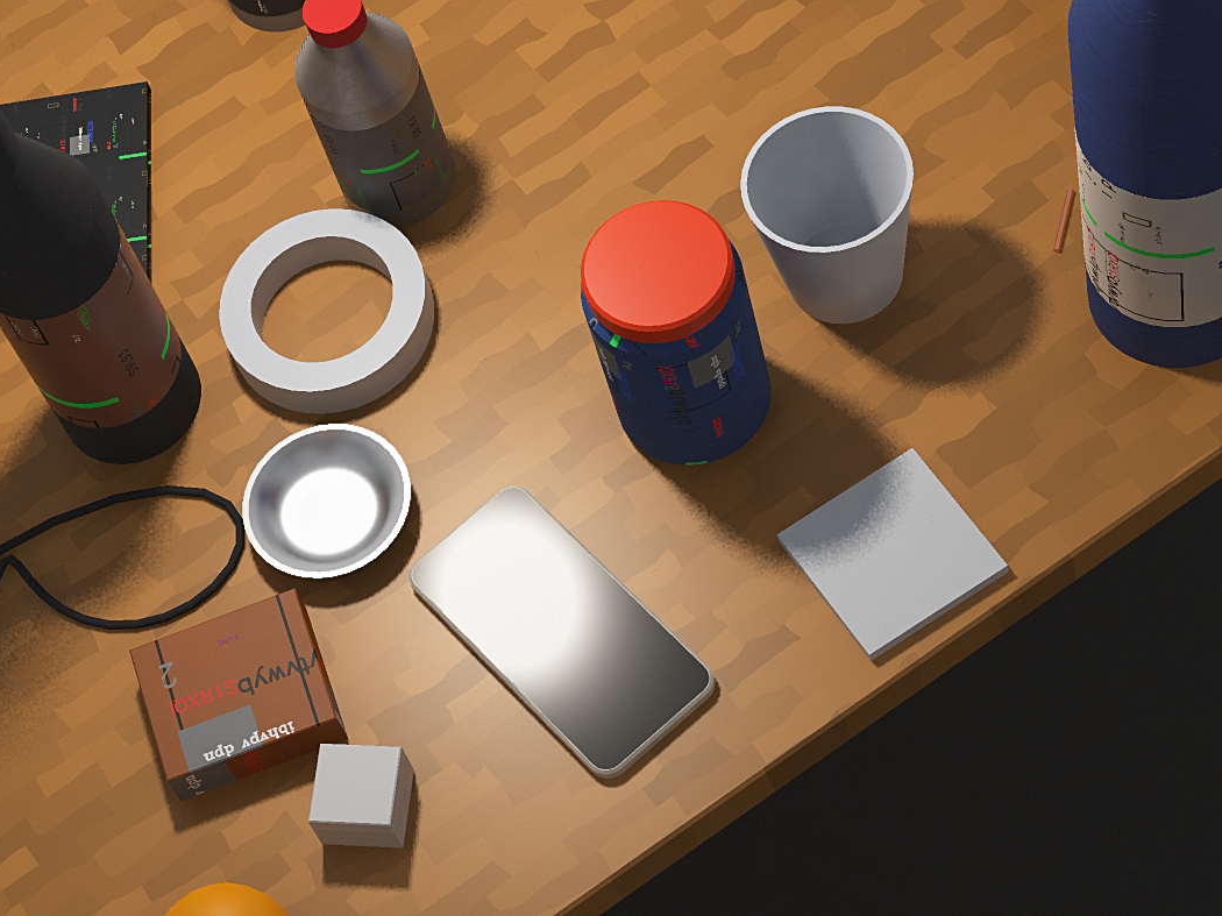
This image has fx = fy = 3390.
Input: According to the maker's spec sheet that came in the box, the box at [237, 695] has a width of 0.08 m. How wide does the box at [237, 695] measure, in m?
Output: 0.08
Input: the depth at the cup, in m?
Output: 1.54
